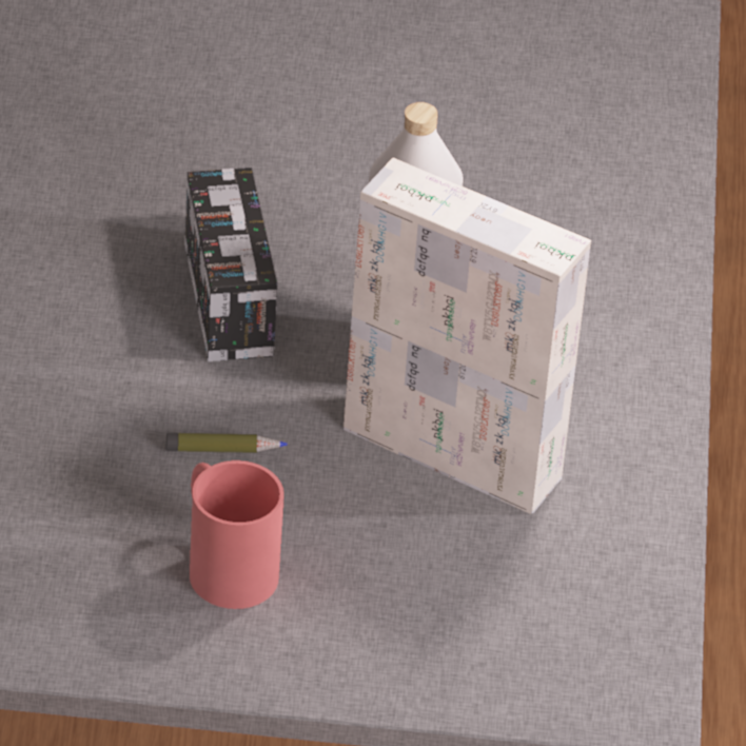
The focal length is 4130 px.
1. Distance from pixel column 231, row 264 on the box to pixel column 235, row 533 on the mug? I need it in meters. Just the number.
0.37
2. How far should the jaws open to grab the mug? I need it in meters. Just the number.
0.08
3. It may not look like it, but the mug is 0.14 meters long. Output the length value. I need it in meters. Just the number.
0.14
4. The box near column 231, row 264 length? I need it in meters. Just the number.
0.2
